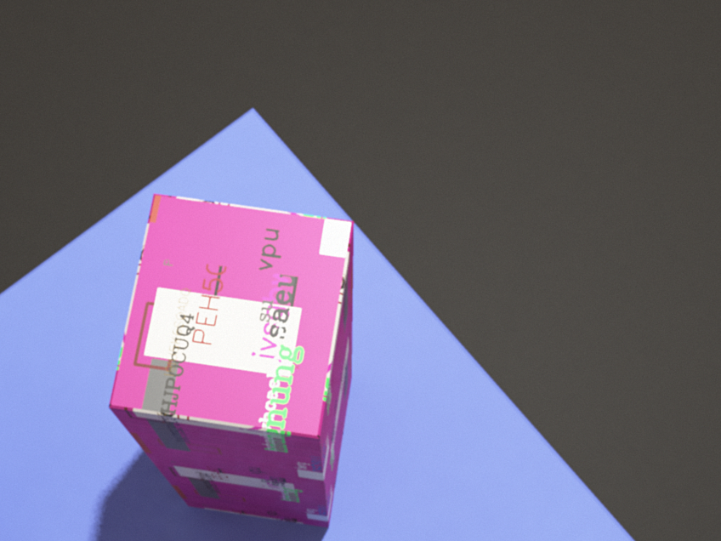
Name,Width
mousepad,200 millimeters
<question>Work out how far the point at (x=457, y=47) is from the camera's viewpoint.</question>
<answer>1497 millimeters</answer>
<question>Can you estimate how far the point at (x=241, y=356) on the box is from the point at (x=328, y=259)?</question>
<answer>43 millimeters</answer>
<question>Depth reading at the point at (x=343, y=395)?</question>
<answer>554 millimeters</answer>
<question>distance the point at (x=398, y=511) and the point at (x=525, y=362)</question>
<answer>779 millimeters</answer>
